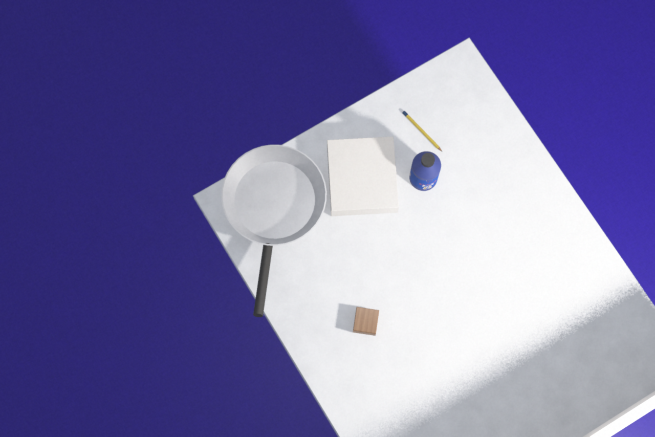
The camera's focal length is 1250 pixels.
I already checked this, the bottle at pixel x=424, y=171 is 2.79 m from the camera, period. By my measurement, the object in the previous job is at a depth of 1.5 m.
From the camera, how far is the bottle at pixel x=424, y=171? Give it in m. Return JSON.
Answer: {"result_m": 2.79}
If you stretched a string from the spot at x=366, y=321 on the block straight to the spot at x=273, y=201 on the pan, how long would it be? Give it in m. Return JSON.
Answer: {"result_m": 0.35}
